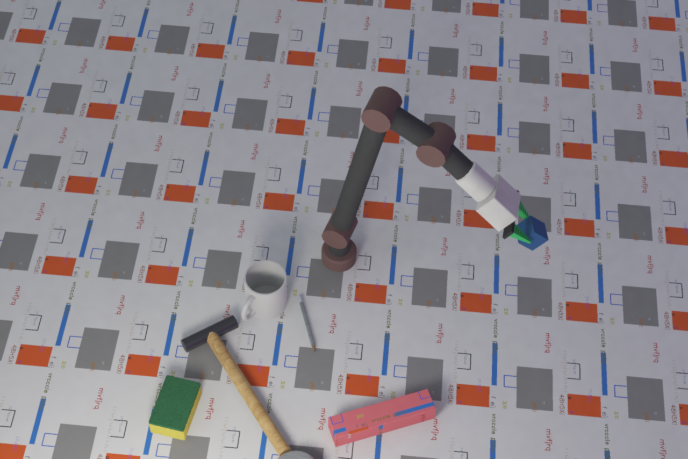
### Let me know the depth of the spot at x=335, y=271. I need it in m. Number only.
2.48

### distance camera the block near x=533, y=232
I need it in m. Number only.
2.18

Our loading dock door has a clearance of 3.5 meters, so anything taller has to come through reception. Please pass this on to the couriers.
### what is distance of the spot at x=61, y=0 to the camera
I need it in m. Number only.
2.93

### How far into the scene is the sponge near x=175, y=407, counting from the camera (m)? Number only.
2.25

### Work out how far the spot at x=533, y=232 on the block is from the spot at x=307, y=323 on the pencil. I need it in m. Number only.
0.49

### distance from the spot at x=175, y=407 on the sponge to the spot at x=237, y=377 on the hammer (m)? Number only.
0.13

